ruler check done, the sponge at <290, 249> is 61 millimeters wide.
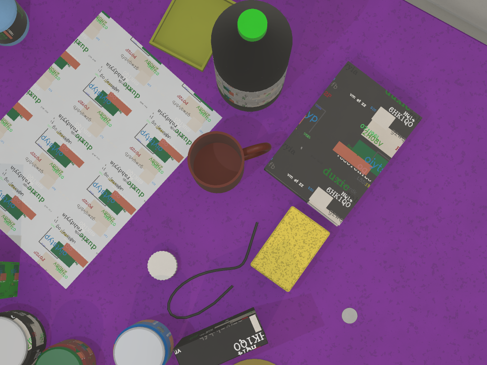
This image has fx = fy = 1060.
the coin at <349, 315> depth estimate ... 1393 millimeters
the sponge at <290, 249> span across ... 61 millimeters
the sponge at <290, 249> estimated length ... 94 millimeters
